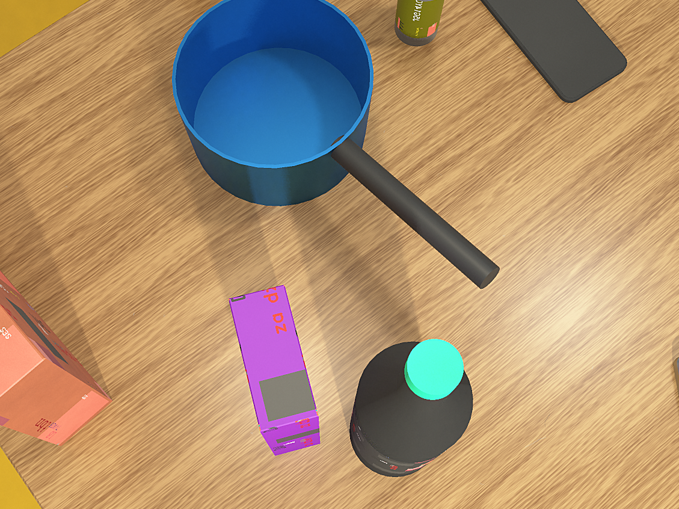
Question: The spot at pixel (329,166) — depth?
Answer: 77 centimeters

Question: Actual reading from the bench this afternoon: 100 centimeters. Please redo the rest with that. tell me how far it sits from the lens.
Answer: 100 centimeters

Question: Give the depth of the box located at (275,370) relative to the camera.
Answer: 77.3 centimeters

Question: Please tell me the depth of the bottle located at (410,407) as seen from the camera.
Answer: 68.4 centimeters

